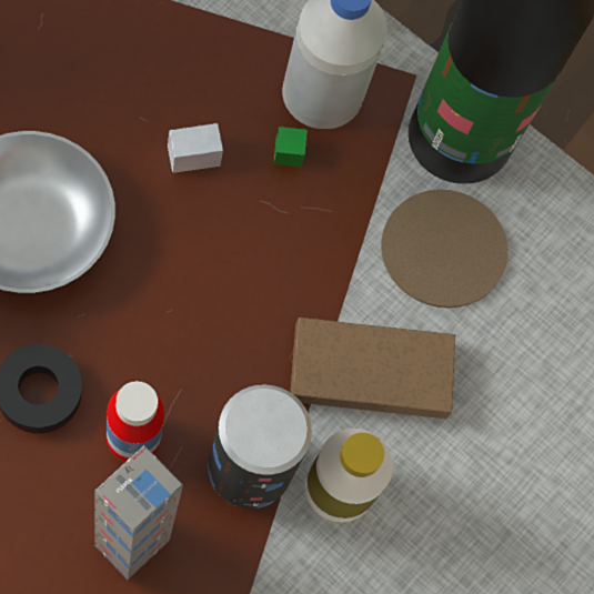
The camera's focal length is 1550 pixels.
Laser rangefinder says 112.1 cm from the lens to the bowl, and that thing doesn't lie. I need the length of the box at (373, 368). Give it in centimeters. 11 cm
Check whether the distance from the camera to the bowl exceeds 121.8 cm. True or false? false
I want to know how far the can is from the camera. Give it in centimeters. 95.8 cm
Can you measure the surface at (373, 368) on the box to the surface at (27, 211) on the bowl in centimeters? 27.1 cm
